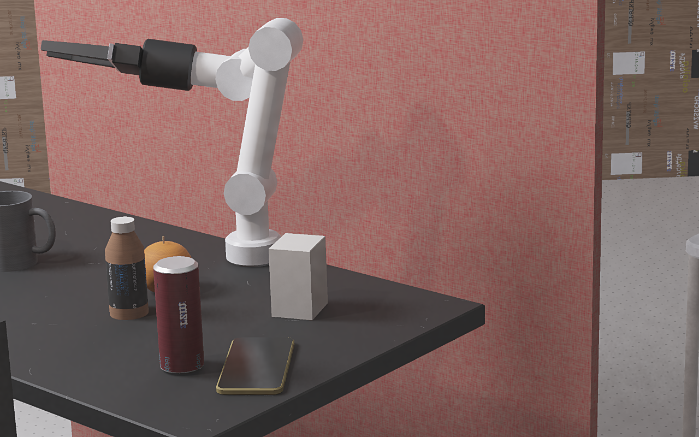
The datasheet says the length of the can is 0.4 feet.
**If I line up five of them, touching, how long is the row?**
That would be 2 feet.

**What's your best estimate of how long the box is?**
0.3 feet end to end.

